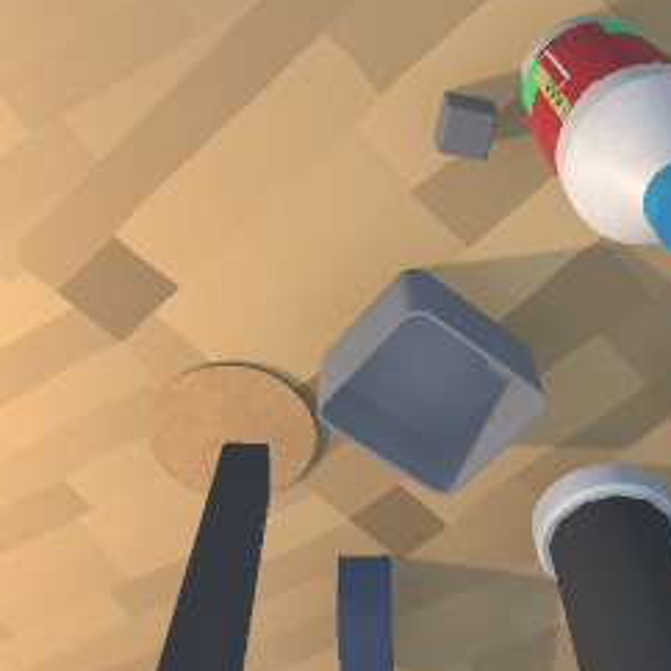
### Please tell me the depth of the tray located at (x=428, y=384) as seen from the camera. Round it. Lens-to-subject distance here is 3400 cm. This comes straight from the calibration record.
That 3400 cm doesn't fit this picture. I'd estimate 49 cm.

